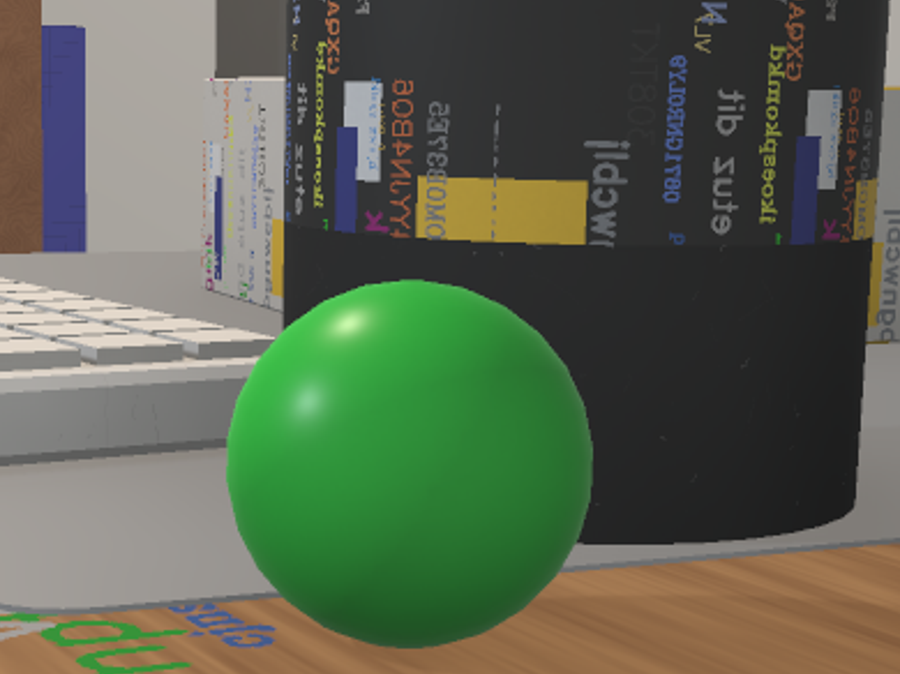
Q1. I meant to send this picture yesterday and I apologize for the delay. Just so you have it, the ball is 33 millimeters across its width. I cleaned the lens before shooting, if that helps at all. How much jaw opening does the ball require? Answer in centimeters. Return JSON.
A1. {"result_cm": 3.3}

